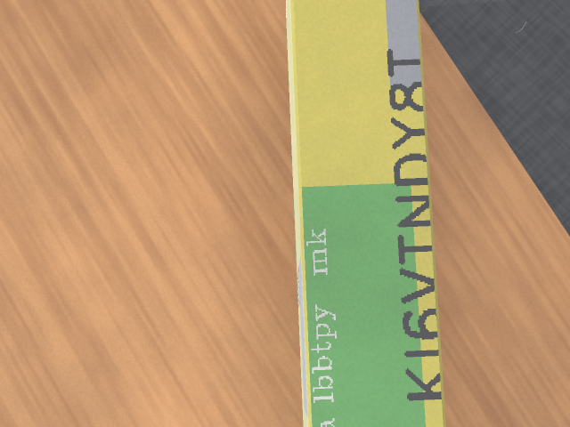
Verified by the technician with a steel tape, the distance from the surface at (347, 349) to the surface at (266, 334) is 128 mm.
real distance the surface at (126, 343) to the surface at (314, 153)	165 mm
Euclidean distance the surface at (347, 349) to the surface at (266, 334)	128 mm
